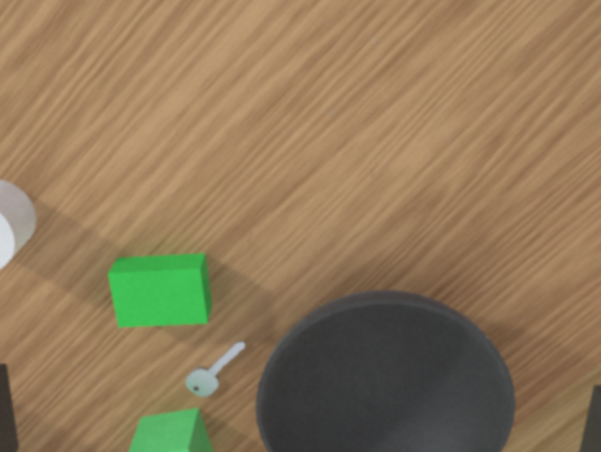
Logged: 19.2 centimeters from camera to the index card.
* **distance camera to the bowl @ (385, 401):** 49 centimeters
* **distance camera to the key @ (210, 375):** 48.6 centimeters
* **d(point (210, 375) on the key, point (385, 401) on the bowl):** 11.9 centimeters
